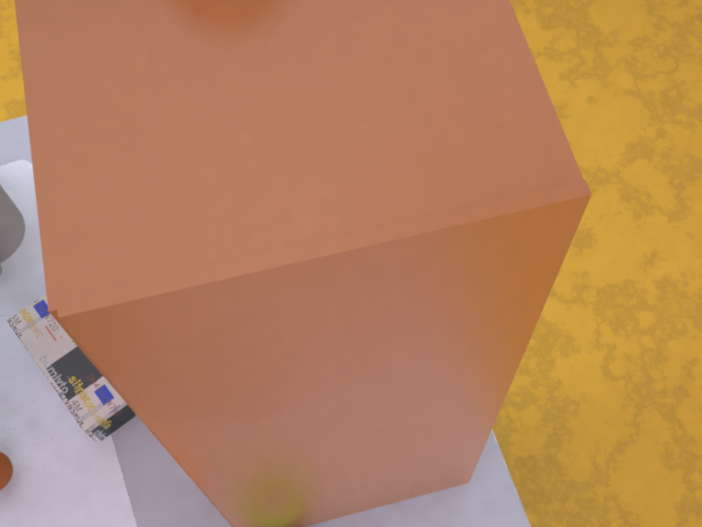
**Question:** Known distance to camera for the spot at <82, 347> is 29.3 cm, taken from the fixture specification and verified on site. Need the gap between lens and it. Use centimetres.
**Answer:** 29.3 cm

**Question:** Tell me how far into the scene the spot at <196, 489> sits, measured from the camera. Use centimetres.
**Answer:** 65.7 cm

